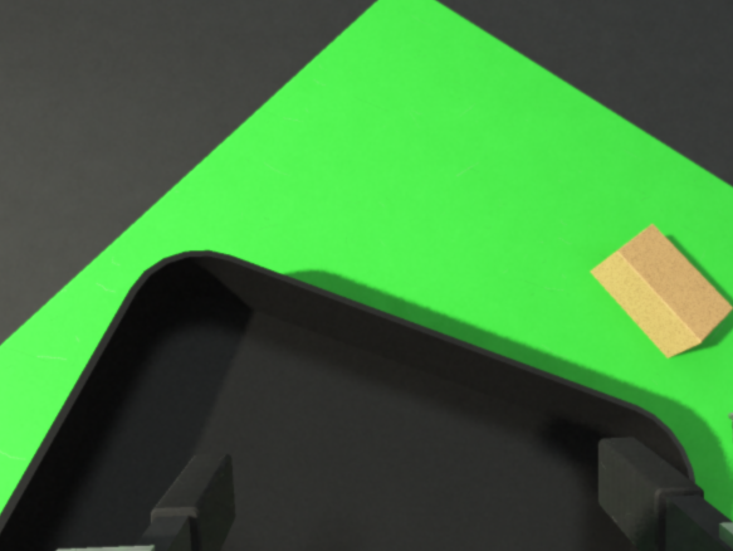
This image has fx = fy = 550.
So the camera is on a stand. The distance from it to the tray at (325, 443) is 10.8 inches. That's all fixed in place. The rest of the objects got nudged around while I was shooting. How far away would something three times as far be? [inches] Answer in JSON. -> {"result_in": 32.4}
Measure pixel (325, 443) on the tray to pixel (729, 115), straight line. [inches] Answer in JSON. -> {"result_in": 77.3}
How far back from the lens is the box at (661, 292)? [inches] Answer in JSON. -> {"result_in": 13.6}
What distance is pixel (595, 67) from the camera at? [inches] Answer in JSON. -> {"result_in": 65.7}
